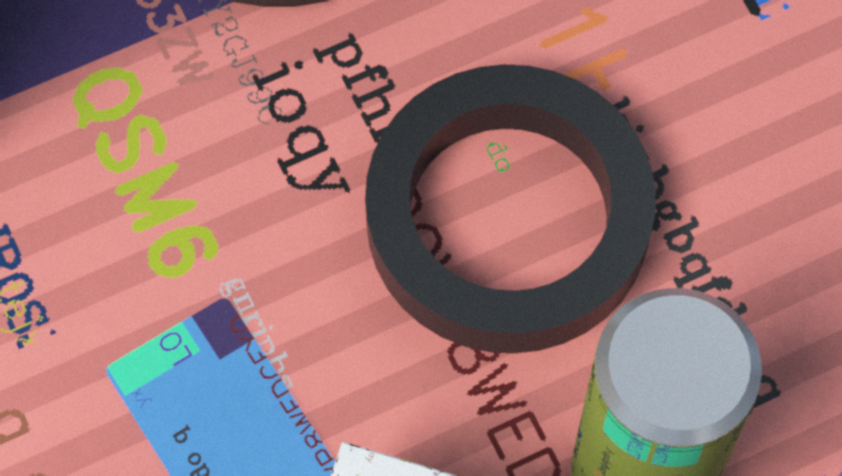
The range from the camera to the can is 73.6 cm.
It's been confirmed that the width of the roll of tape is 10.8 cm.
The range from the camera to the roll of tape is 89.3 cm.
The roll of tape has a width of 10.8 cm.
